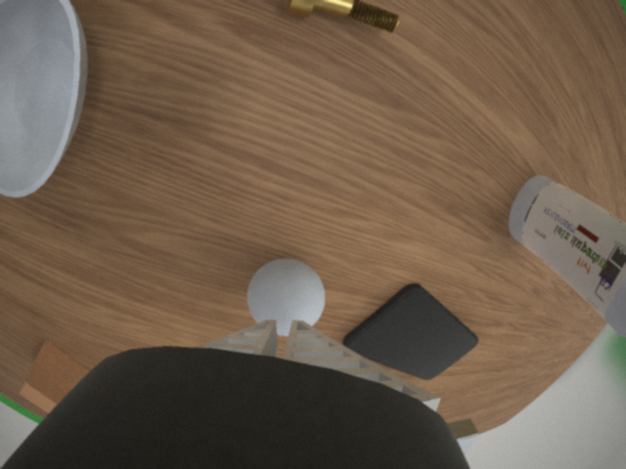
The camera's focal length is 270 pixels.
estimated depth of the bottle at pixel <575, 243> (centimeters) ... 10.7
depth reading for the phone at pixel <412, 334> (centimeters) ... 19.4
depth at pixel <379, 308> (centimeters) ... 18.1
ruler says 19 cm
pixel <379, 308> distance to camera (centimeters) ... 19
